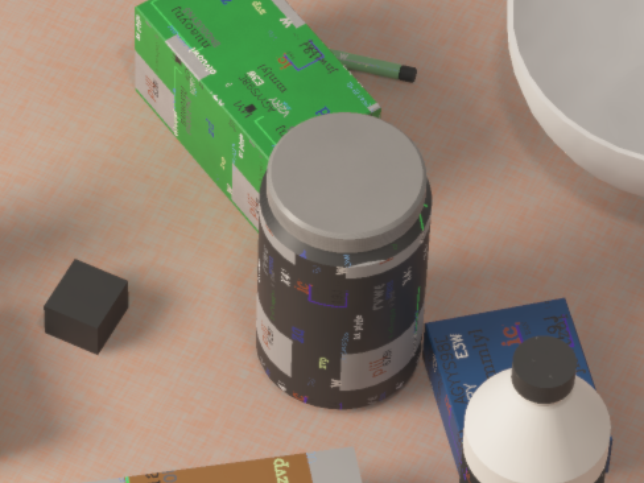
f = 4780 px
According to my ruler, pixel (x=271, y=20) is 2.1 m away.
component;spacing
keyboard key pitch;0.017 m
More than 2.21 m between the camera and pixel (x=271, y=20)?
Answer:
no
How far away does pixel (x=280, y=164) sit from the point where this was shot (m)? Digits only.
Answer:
1.97
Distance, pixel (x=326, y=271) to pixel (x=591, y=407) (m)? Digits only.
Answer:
0.13
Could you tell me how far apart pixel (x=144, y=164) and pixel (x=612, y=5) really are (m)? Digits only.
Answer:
0.23
